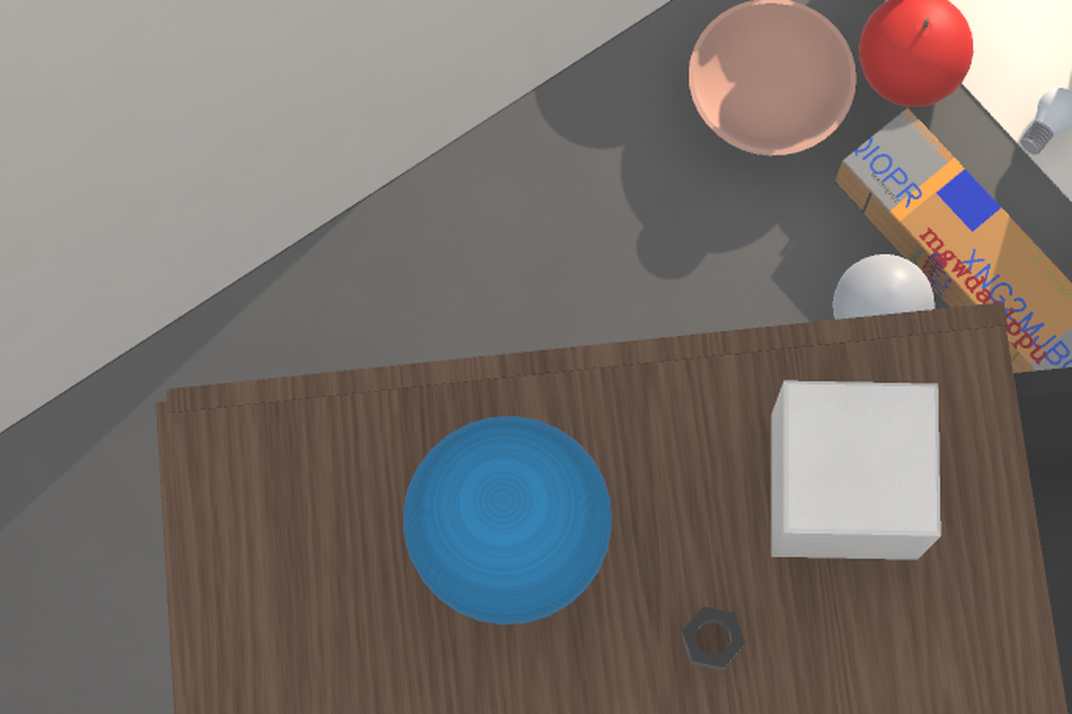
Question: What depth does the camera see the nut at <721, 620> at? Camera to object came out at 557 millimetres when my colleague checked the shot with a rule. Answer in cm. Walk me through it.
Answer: Depth = 55.7 cm (given)
There's nothing to calculate: the depth is 55.7 cm.
